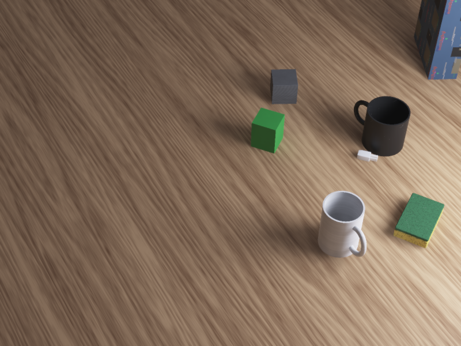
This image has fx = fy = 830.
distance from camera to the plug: 1.69 m
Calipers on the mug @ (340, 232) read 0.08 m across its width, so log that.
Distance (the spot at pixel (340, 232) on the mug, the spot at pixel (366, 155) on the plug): 0.29 m
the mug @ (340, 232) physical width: 0.08 m
